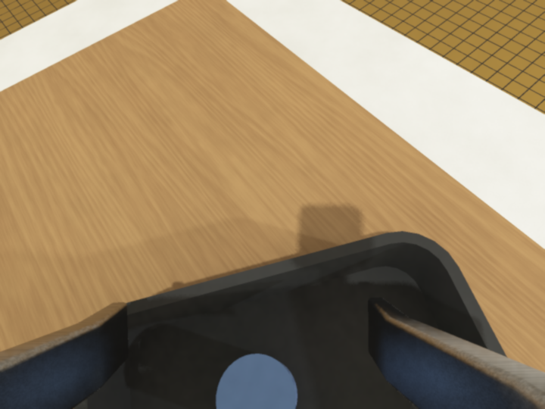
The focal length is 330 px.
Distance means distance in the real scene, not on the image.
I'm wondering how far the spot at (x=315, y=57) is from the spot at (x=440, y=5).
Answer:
136.4 cm
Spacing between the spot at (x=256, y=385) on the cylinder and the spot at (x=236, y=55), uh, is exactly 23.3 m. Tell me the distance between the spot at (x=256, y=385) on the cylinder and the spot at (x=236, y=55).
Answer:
Roughly 23.3 cm. The 23.3 m figure must have the wrong number or unit.
